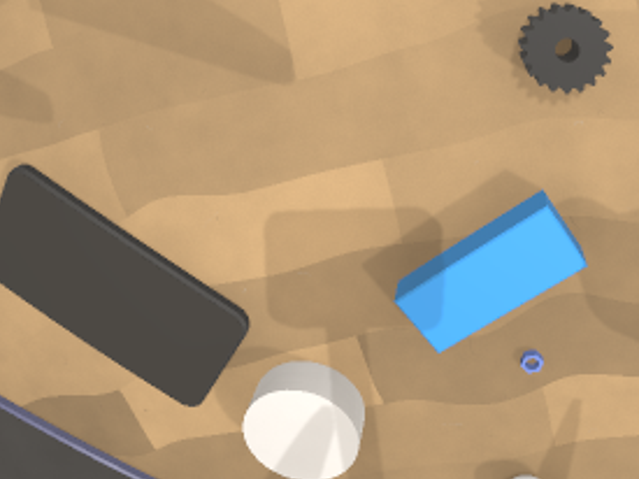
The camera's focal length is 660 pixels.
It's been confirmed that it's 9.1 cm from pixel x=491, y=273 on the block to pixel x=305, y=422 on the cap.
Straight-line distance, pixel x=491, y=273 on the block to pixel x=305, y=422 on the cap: 9.1 cm.
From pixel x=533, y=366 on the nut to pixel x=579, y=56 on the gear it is 11.7 cm.
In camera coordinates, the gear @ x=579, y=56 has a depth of 17.3 cm.
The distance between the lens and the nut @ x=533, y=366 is 23.3 cm.
